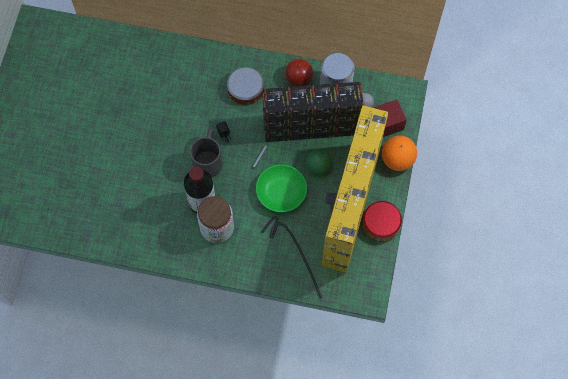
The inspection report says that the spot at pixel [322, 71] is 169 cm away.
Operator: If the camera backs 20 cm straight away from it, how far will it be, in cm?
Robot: 189 cm.
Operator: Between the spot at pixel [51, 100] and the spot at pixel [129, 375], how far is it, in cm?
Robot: 61 cm.
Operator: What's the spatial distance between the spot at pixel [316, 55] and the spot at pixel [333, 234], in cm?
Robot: 72 cm.
